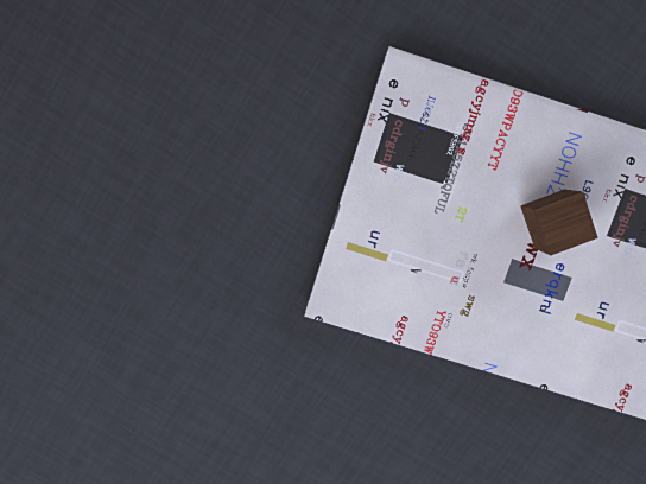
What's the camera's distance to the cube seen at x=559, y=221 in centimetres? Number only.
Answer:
27.4
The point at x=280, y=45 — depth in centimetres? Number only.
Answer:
29.9
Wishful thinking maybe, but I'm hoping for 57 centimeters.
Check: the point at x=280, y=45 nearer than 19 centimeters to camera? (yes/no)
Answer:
No
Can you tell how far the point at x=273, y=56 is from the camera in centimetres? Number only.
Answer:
30
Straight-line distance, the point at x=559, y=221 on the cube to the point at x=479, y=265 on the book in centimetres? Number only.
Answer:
4.5
